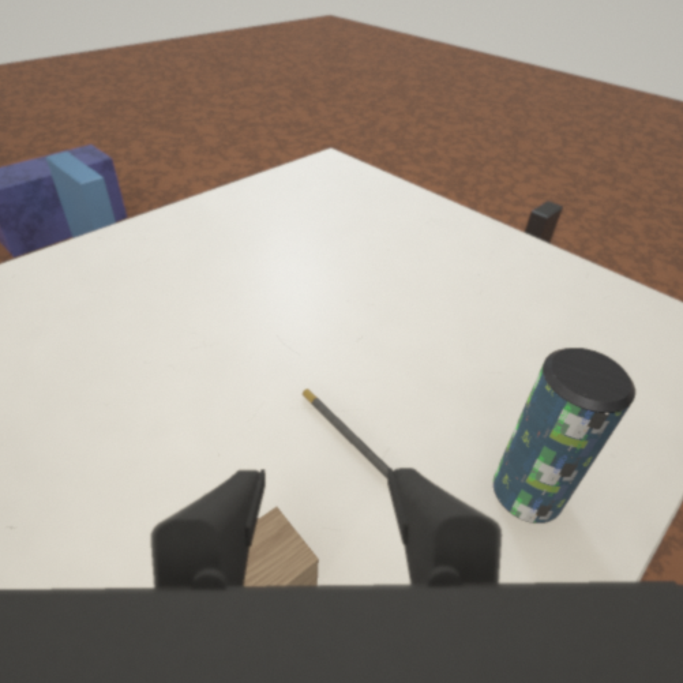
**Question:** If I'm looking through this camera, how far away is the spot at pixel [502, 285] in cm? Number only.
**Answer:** 60.1

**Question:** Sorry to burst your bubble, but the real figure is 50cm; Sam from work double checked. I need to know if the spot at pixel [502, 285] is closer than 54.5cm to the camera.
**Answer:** yes

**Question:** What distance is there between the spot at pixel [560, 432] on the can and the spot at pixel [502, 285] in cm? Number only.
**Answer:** 26.5

